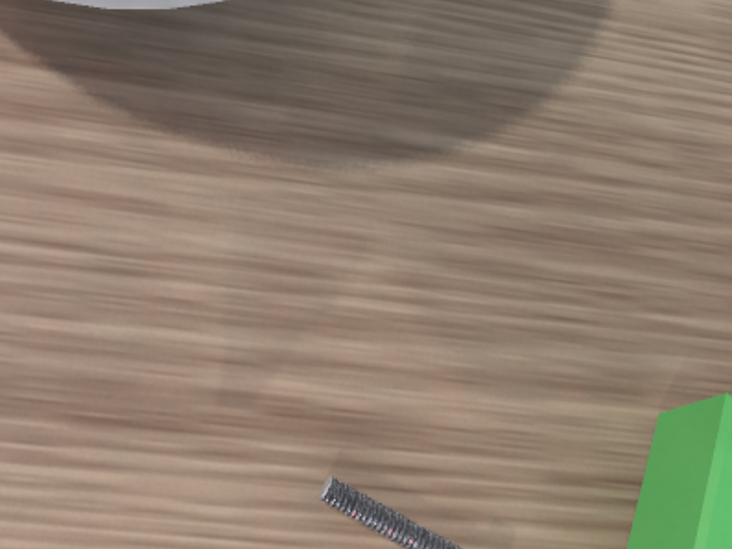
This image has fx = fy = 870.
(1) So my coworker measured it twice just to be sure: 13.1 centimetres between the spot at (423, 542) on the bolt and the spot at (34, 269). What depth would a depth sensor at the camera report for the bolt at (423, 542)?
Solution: Depth: 23.4 centimetres.
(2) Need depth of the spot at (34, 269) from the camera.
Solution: The depth is 23.9 centimetres.
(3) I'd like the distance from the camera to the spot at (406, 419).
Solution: That's 25.4 centimetres.
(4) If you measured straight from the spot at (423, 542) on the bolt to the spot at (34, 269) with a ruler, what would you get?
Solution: The stated value is 13.1 centimetres.
